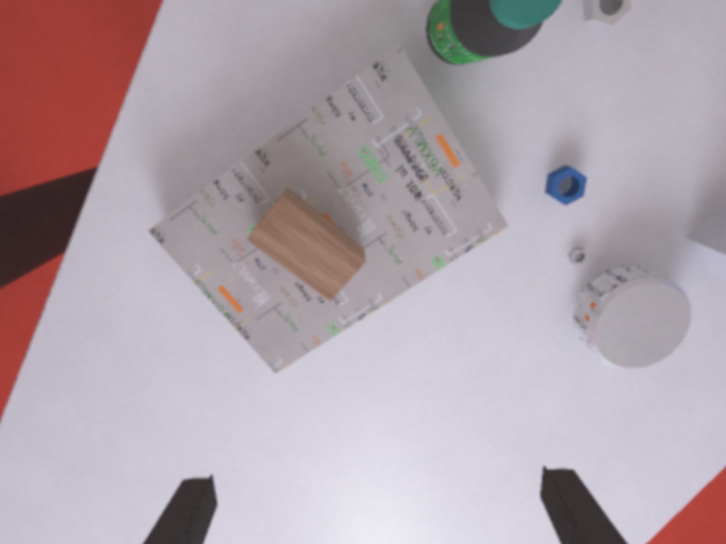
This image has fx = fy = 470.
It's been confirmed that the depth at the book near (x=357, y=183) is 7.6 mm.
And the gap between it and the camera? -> 7.6 mm can't be right. It looks like about 341 mm.
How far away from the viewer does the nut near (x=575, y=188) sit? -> About 370 mm from the camera.
